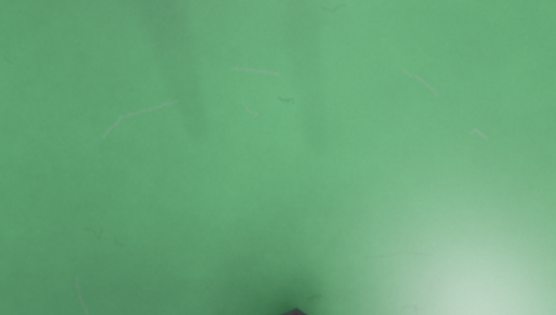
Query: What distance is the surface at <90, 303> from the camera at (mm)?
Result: 174 mm.
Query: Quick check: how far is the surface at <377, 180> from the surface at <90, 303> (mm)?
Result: 90 mm.
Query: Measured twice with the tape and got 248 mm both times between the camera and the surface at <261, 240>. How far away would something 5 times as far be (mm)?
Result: 1240 mm.
